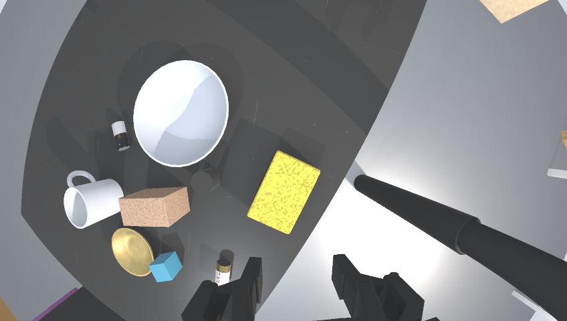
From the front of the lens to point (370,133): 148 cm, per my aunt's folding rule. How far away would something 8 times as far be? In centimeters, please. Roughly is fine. 1184 cm
